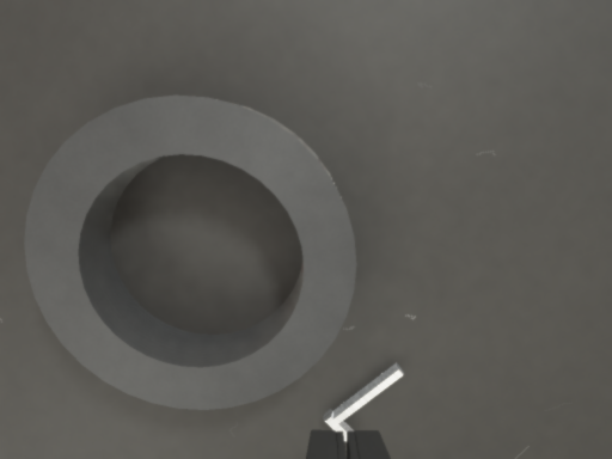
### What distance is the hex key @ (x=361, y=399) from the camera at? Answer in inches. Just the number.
7

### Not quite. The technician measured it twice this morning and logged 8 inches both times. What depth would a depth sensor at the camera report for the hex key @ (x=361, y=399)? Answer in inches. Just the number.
8

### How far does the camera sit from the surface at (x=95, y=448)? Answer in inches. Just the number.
8.6

